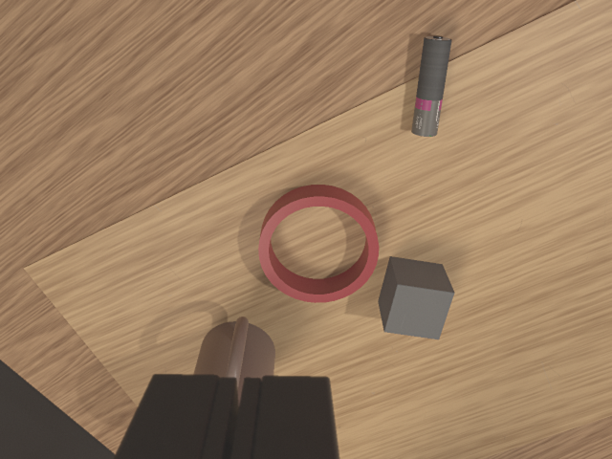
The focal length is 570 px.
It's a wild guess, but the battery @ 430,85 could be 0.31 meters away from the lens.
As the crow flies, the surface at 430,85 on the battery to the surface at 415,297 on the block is 0.154 meters.
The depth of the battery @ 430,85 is 0.381 meters.
